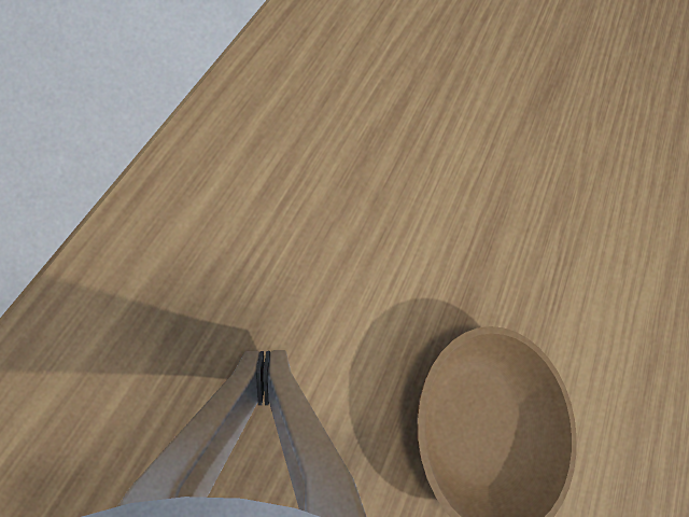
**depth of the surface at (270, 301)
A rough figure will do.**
Roughly 17 cm

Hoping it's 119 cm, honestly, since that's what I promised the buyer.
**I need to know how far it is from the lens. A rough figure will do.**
Roughly 17 cm

